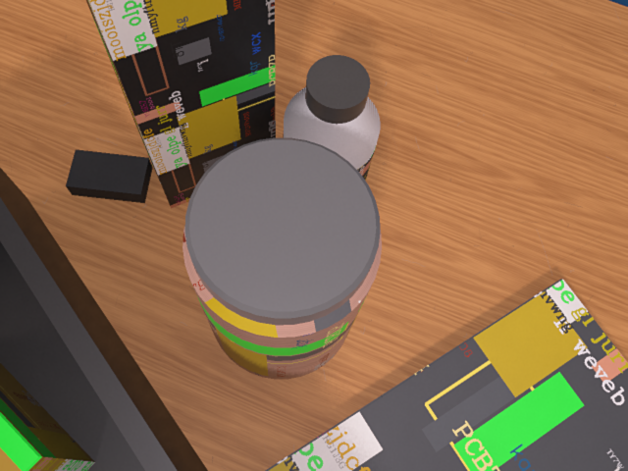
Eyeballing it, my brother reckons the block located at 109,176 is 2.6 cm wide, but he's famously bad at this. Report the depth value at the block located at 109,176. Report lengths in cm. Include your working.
True size ≈ 2.8 cm
Endpoints: (106, 199), (111, 154)
Apparent size = sqrt((111 - 106)^2 + (199 - 154)^2) = 45 px
Focal length ≈ 630 px
Distance from the camera = focal length * true size / apparent size = 630 * 2.8 / 45 = 39.2 cm
